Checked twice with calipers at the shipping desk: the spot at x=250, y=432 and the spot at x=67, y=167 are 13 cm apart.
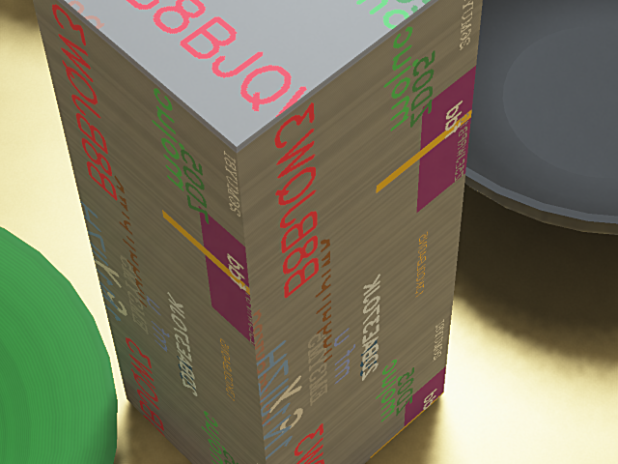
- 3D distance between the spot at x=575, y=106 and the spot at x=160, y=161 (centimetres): 19
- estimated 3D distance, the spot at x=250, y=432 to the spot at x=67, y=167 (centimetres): 13
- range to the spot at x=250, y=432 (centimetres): 34
